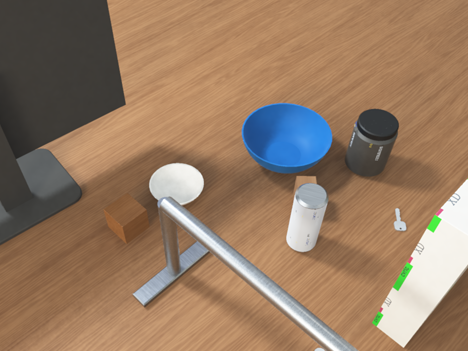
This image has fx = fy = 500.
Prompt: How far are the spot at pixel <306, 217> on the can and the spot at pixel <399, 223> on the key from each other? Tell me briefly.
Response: Approximately 8.9 in.

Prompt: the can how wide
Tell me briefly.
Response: Something like 2 in.

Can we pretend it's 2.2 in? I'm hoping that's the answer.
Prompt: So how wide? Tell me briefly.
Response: Maybe 2 in.

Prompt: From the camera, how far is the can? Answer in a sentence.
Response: I'd say 31.9 in.

